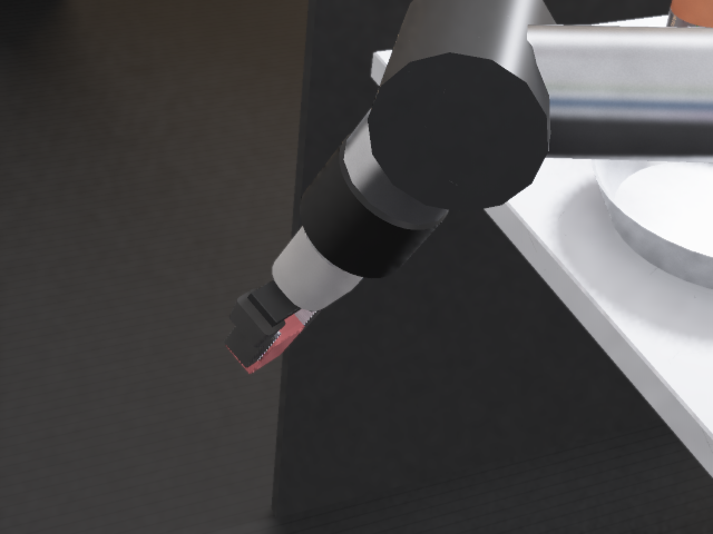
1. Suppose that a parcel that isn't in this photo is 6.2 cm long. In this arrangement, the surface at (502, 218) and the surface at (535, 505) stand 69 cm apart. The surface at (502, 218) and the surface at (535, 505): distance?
69 cm
